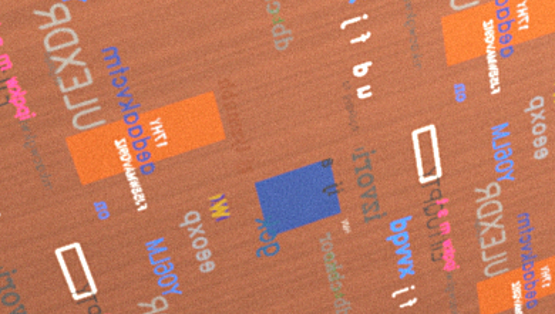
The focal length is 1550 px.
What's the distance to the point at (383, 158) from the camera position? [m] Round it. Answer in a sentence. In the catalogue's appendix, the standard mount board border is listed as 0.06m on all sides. The camera is 0.41m from the point at (383, 158).
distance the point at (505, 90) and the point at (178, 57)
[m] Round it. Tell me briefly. Around 0.09m.
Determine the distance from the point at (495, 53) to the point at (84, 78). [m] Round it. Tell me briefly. ~0.11m
